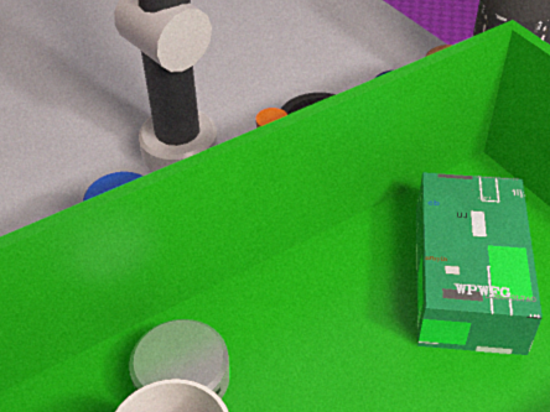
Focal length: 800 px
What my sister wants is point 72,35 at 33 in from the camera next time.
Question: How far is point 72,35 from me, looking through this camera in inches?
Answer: 42.7

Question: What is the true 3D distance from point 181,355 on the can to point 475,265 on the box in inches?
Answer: 10.8

